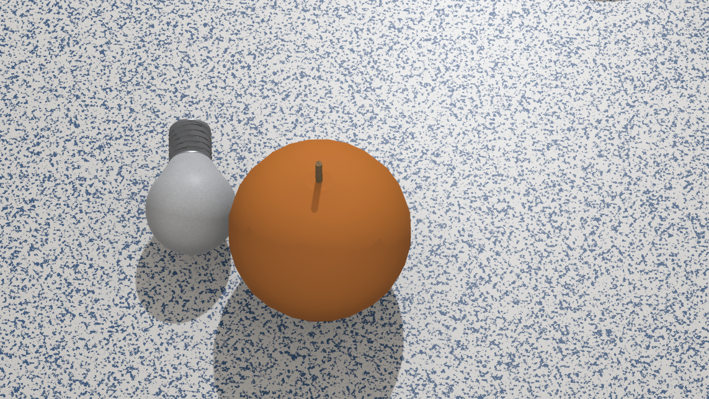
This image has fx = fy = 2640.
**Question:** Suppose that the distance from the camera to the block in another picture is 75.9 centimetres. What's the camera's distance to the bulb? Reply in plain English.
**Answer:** The camera is 99.2 centimetres from the bulb.

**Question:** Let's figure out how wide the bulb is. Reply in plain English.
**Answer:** Maybe 3 centimetres.

